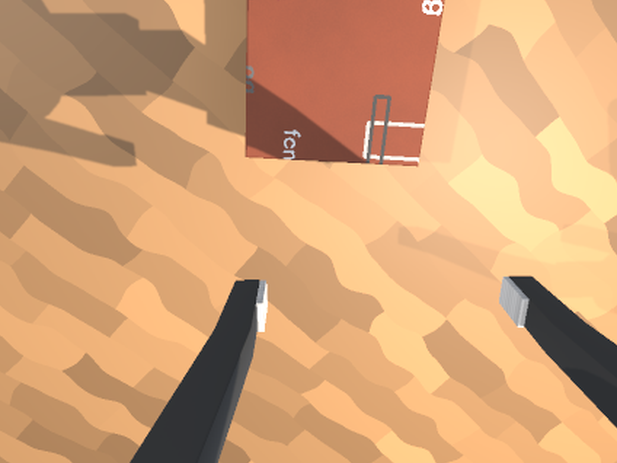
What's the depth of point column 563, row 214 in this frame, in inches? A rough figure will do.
Close to 11 inches.
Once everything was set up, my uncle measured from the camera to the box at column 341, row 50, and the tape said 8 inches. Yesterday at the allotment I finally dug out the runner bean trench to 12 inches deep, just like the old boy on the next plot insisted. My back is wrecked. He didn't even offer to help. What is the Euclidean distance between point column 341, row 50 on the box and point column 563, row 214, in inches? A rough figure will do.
It comes to 7 inches.
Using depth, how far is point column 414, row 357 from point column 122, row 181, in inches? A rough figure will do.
Straight line: 9 inches.
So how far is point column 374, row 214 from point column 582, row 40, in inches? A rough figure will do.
I get 6 inches.
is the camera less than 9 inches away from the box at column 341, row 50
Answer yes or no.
yes
